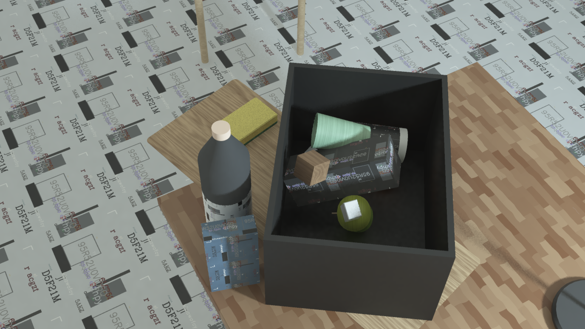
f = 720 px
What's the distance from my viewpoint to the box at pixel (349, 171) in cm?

128.5 centimetres

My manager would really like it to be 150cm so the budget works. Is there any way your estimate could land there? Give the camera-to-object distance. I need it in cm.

128.5 centimetres

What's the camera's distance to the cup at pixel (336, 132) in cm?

132.2 centimetres

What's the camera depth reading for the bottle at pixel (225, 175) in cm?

118.6 centimetres

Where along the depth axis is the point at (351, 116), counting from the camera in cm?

146.4 centimetres

